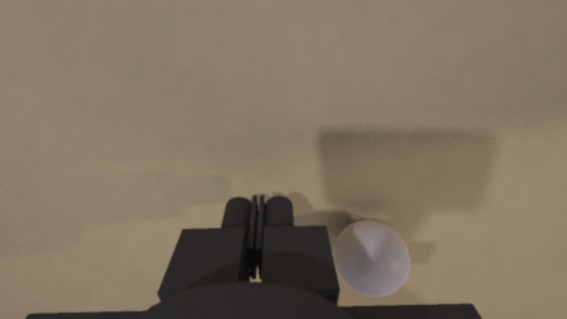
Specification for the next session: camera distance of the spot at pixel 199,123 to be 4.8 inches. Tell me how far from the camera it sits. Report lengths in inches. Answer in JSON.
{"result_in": 4.7}
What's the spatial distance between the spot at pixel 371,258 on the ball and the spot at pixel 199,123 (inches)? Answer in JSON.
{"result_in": 4.1}
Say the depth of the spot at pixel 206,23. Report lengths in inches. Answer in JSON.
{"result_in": 3.7}
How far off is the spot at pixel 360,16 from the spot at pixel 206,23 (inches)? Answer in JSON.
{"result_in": 2.2}
